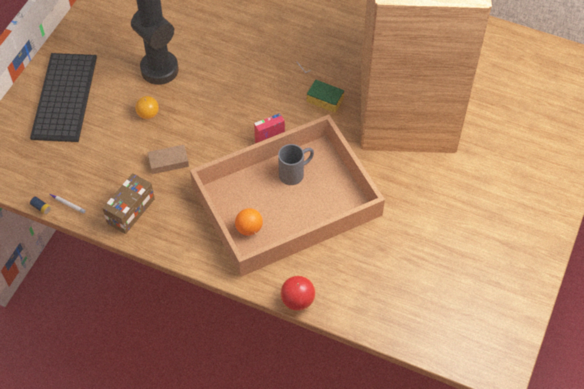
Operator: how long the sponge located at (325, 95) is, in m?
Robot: ~0.09 metres
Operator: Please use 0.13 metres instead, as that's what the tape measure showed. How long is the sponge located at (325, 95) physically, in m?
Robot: 0.13 metres
